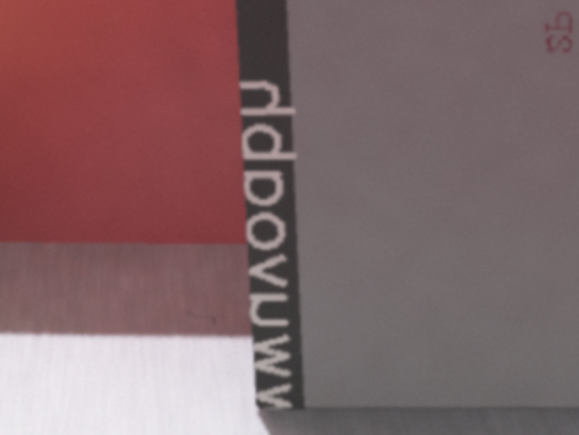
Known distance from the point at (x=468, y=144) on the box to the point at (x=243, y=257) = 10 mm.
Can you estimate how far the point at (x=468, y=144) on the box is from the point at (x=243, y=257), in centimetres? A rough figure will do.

About 10 cm, going by the photo. Is 10 mm a typo?

